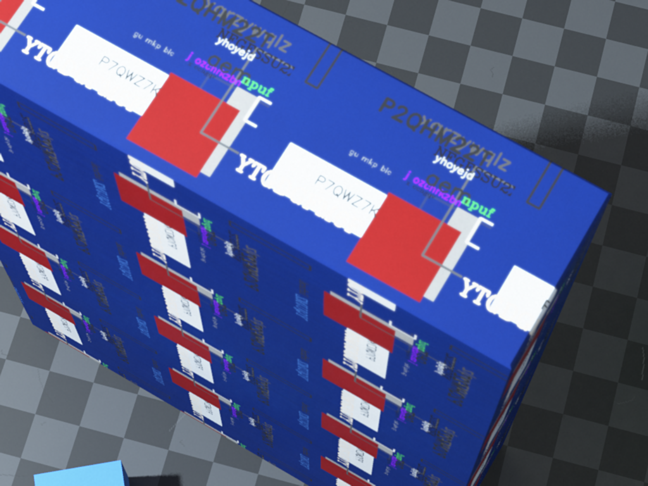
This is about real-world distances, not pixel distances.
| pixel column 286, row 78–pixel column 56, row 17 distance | 6.3 cm |
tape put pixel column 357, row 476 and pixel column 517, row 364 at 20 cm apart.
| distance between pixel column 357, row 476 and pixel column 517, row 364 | 20 cm |
